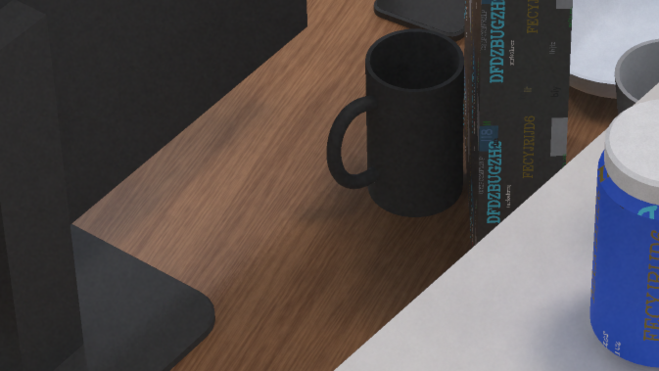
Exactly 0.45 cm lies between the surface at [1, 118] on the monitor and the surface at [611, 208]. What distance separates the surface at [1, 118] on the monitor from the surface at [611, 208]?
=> Roughly 0.45 m. The 0.45 cm figure must have the wrong number or unit.
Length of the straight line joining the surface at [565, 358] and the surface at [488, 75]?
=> 0.33 m
